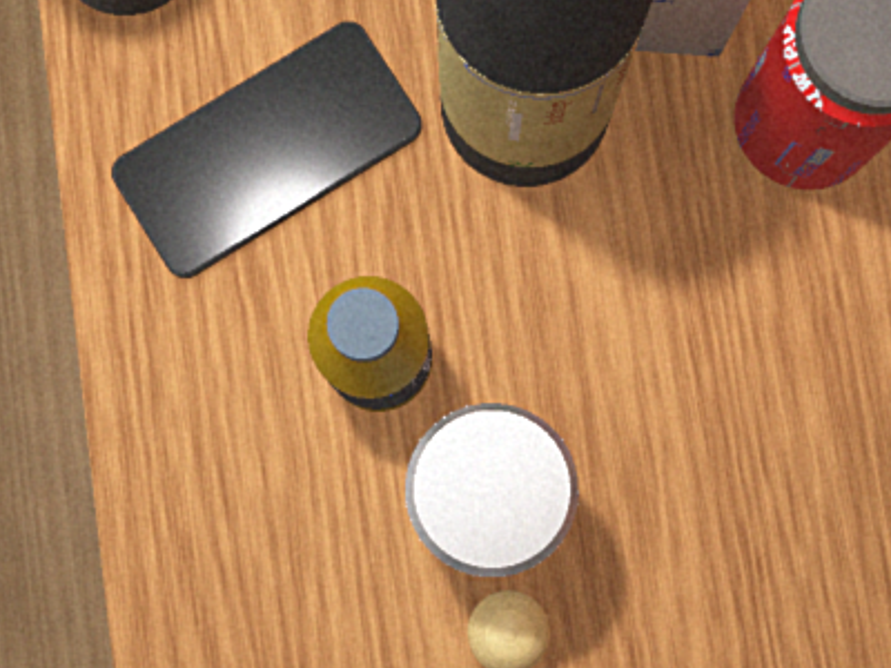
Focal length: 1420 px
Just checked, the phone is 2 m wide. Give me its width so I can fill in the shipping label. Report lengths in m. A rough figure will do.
That 2 m doesn't fit this picture. I'd estimate 0.07 m.

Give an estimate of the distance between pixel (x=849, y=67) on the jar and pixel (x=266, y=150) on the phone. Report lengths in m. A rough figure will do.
Looks like 0.29 m.

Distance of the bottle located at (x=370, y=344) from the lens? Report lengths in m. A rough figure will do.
That's 0.6 m.

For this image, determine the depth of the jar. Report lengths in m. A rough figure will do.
Around 0.59 m.

